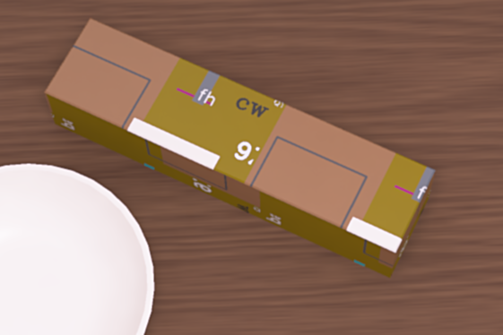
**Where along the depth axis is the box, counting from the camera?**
around 70.4 cm

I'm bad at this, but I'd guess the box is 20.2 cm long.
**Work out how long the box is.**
around 19.3 cm

